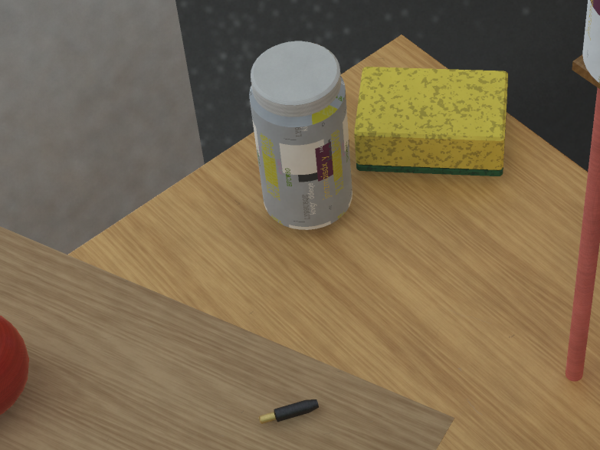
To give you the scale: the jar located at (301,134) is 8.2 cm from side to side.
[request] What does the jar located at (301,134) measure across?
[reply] 8.2 cm
